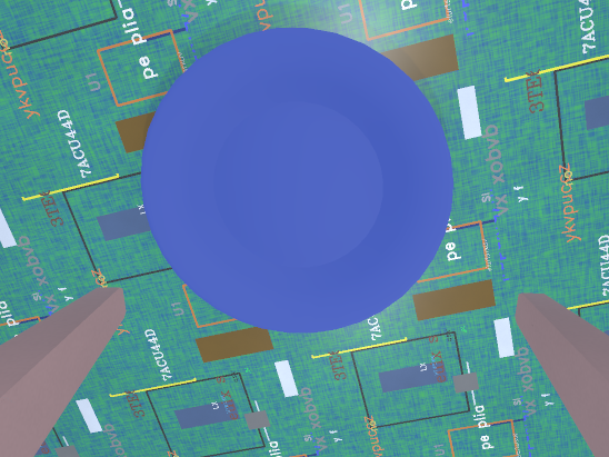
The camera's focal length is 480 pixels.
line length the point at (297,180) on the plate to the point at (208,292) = 11.1 cm.
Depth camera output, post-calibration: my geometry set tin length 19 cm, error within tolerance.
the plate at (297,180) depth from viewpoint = 35.5 cm.
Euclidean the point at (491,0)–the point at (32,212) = 37.4 cm.
